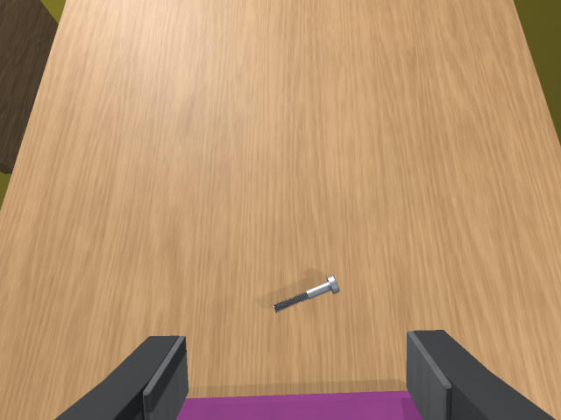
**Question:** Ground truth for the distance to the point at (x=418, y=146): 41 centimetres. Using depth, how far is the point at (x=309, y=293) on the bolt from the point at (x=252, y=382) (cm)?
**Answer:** I get 9.2 centimetres.

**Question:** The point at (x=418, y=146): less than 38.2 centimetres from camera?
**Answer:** no

